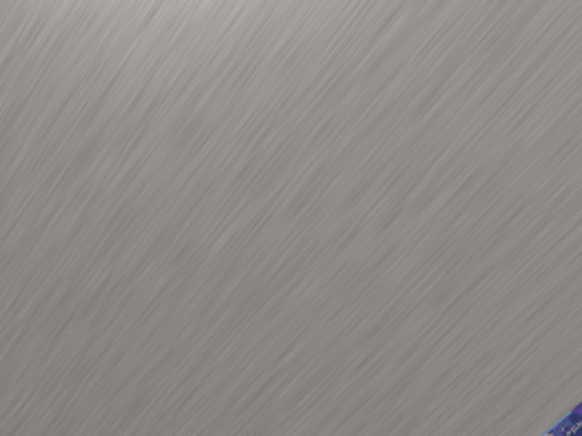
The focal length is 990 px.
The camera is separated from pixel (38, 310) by 0.261 meters.
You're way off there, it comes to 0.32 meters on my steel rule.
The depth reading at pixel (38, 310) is 0.32 meters.
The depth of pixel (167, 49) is 0.276 meters.
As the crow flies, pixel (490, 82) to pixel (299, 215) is 0.068 meters.
